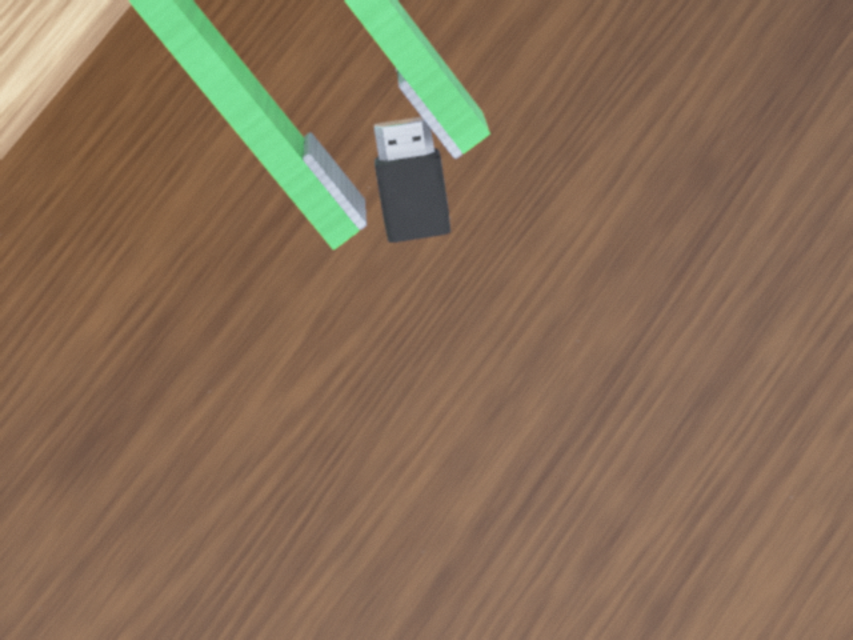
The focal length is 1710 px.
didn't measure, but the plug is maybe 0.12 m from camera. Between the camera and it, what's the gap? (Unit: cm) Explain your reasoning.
Real span: about 1.7 cm
Edges: (377, 184), (443, 174)
Apparent span = sqrt((443 - 377)^2 + (184 - 174)^2) = 67 px
Distance from the camera = focal length * real span / apparent span = 1710 * 1.7 / 67 = 43.4 cm
